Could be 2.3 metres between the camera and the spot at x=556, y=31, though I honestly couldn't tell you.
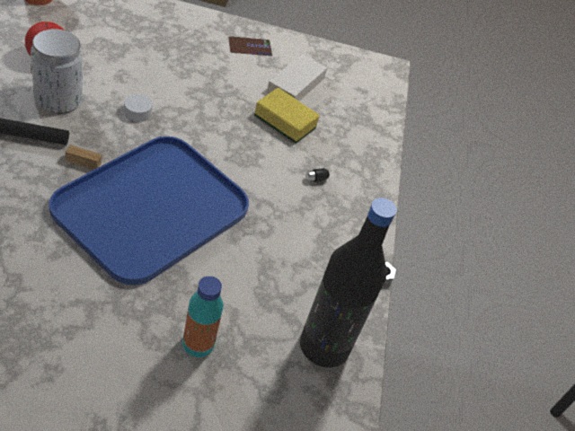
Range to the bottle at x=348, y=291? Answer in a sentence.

The camera sees the bottle at x=348, y=291 at a depth of 0.958 metres.

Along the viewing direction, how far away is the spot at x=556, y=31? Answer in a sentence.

In camera coordinates, the spot at x=556, y=31 has a depth of 3.248 metres.

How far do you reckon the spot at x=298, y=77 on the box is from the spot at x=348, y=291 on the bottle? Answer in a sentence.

A straight line from the spot at x=298, y=77 on the box to the spot at x=348, y=291 on the bottle would be 0.629 metres long.

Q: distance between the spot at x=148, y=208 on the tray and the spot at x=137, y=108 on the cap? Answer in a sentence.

From the spot at x=148, y=208 on the tray to the spot at x=137, y=108 on the cap it is 0.218 metres.

